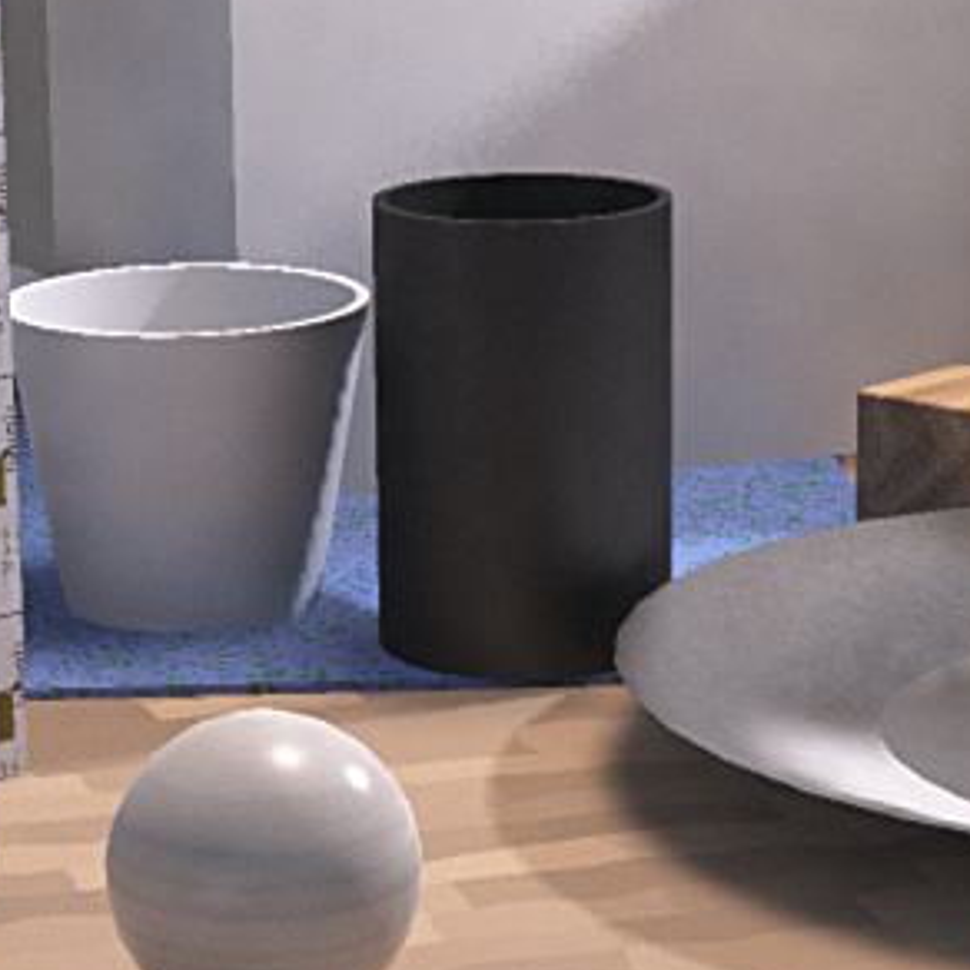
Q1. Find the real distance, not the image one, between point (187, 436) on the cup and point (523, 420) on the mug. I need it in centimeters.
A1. Estimated: 8.6 centimeters.

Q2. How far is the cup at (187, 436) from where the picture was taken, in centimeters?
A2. Roughly 89.3 centimeters from the viewpoint.

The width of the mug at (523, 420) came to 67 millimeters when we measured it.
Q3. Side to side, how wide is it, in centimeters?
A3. From what you told me, 6.7 centimeters.

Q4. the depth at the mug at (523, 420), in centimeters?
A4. That's 83.9 centimeters.

